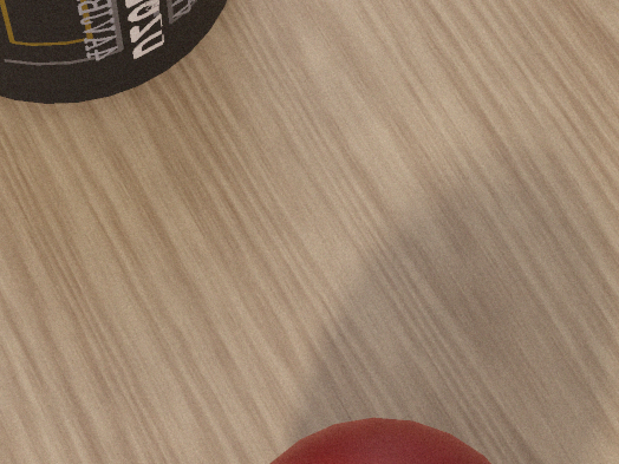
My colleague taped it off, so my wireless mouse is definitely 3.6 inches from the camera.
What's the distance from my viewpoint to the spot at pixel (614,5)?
19.2 inches
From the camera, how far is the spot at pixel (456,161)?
18.5 inches
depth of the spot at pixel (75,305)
17.8 inches
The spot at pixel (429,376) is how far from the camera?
17.5 inches
